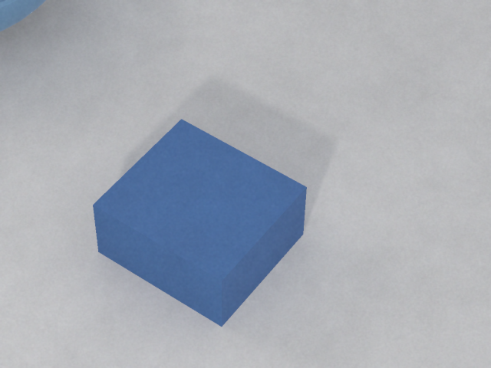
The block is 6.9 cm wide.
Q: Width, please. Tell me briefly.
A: The span of the block from edge to edge is 6.9 cm.
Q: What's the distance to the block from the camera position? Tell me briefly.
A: In camera coordinates, the block has a depth of 50.4 cm.
